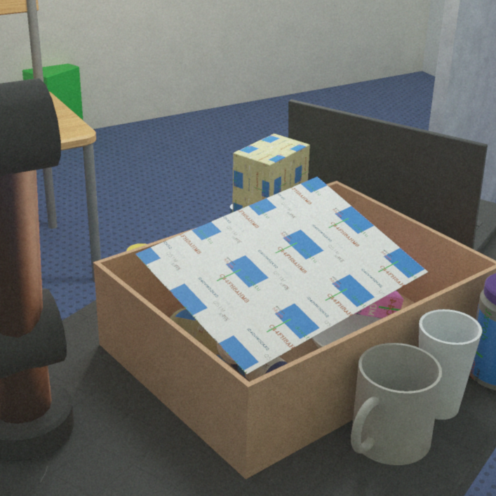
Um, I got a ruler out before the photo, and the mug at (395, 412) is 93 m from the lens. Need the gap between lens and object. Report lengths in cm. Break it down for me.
93 m can't be right, so I'll go by the picture.
Actual size: about 8.5 cm
Edges: (355, 398), (435, 409)
Size in the image = sqrt((435 - 355)^2 + (409 - 398)^2) = 81 px
Focal length: about 880 px
Distance = focal length * actual size / size in the image = 880 * 8.5 / 81 = 92.3 cm
